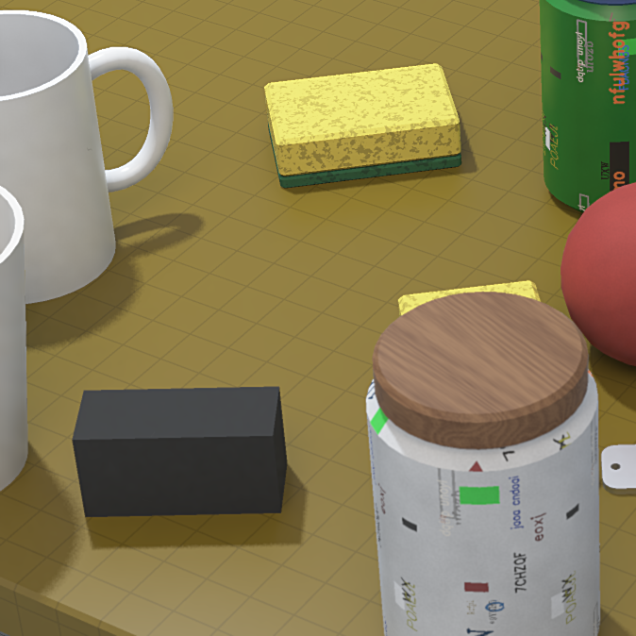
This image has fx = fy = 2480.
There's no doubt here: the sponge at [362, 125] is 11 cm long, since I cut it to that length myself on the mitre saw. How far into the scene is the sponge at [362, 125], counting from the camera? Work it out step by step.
Actual size ~ 11.0 cm (as stated)
Opposite edges: (270, 136), (457, 113)
Size in the image = sqrt((457 - 270)**2 + (136 - 113)**2) = 188 px
Depth = focal length * actual size / size in the image = 2480 * 11.0 / 188 = 145.1 cm
